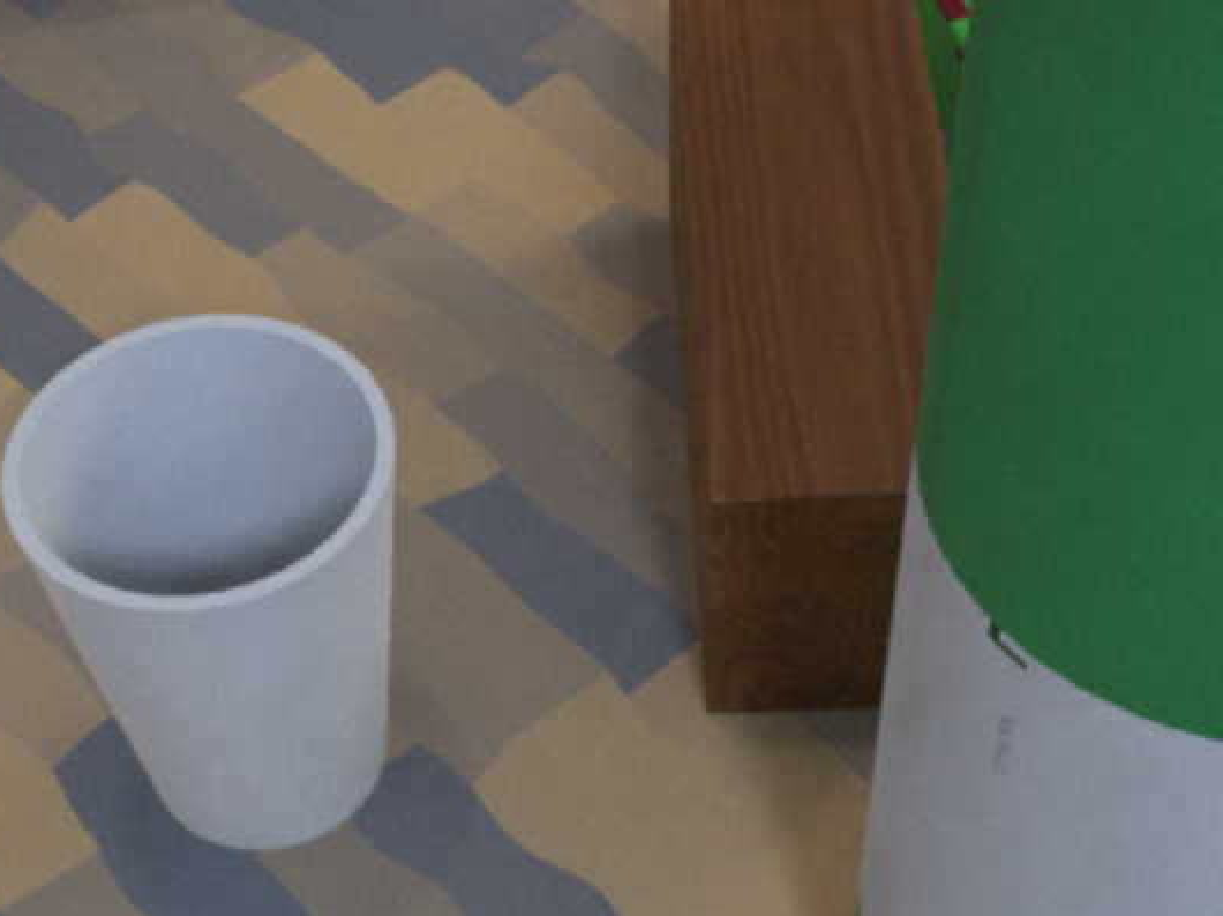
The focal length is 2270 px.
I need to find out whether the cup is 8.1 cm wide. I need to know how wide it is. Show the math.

Depth ≈ 39.2 cm
Edge pixels: (42, 581), (388, 581)
Apparent size = 388 - 42 = 346 px
Real size = depth × apparent size / focal length = 39.2 × 346 / 2270 = 6.0 cm
